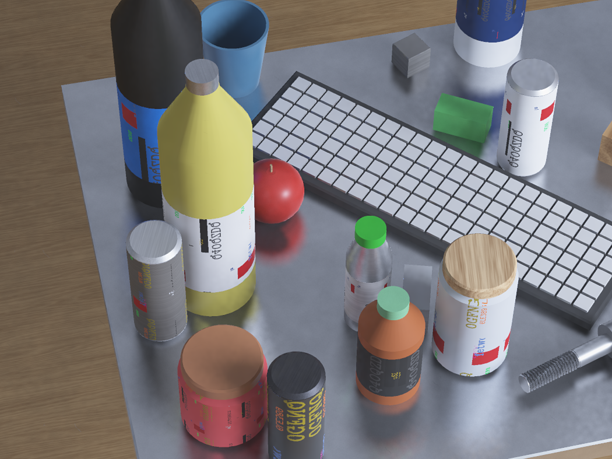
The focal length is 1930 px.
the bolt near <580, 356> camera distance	6.2 feet.
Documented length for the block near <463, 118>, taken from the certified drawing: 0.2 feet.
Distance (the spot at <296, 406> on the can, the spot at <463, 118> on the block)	1.5 feet.
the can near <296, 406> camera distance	5.6 feet.
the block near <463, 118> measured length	0.2 feet.
